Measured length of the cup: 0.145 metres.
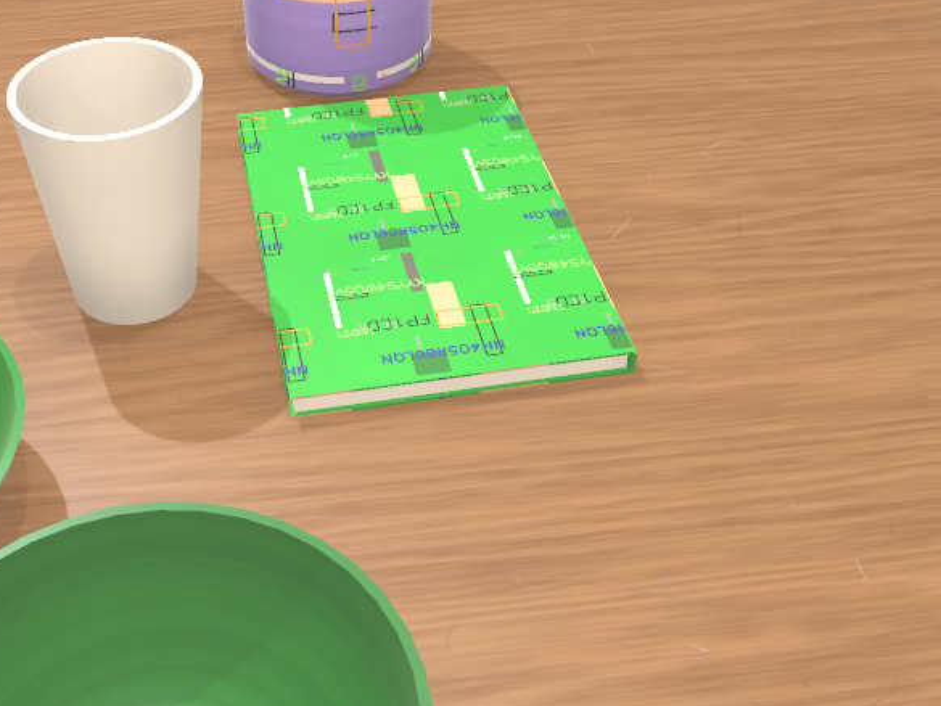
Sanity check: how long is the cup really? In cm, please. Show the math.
Real size ≈ 14.5 cm, as given
No estimate is needed, so the answer is 14.5 cm.
